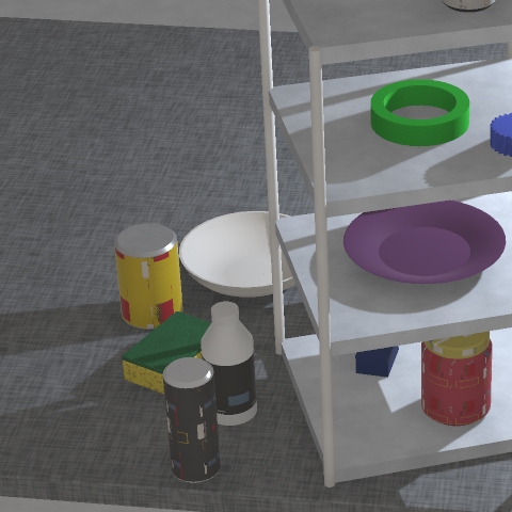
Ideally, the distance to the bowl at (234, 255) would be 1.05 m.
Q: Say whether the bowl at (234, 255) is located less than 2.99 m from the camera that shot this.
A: Yes.
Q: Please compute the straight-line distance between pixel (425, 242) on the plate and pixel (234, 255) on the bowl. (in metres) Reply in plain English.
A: About 0.4 m.
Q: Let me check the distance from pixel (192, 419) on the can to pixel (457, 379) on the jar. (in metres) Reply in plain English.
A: They're about 0.29 m apart.
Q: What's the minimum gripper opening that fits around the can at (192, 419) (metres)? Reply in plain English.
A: I'd say 0.05 m.
